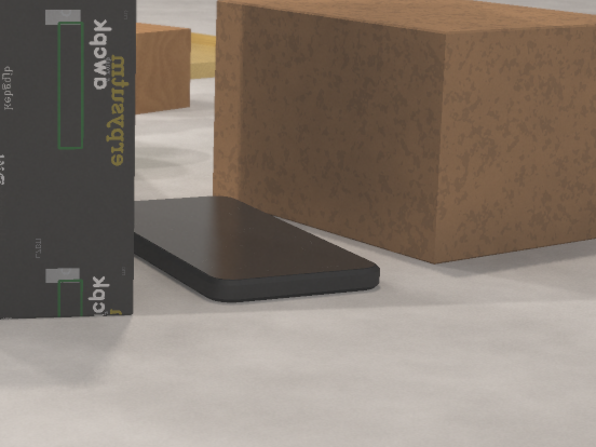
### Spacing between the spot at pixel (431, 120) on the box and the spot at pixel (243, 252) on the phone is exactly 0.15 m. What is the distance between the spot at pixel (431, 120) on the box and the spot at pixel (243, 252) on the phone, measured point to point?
0.15 m

